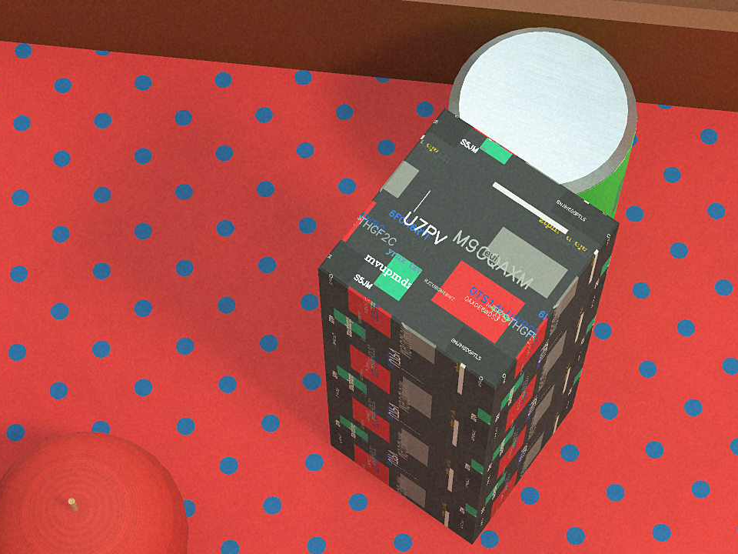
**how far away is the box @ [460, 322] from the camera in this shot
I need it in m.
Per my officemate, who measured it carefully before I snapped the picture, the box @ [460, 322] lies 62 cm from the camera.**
0.62

